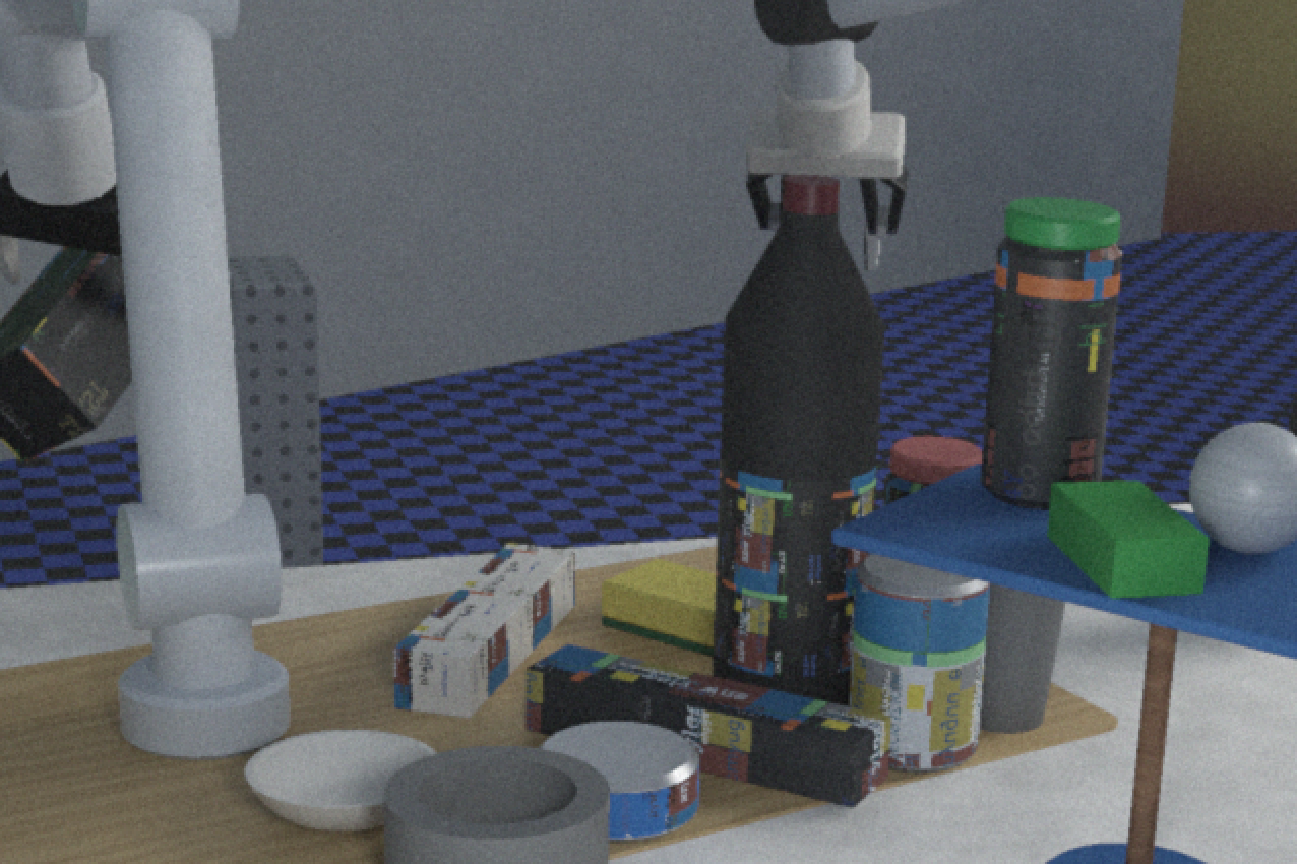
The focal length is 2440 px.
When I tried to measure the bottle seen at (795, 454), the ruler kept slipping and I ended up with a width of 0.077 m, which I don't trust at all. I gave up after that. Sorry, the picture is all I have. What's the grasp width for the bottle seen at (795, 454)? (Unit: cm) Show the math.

Distance from the camera ~ 133.5 cm
Opposite edges: (722, 437), (877, 442)
Span in pixels = sqrt((877 - 722)**2 + (442 - 437)**2) = 155 px
True span = distance from the camera * span in pixels / focal length = 133.5 * 155 / 2440 = 8.5 cm
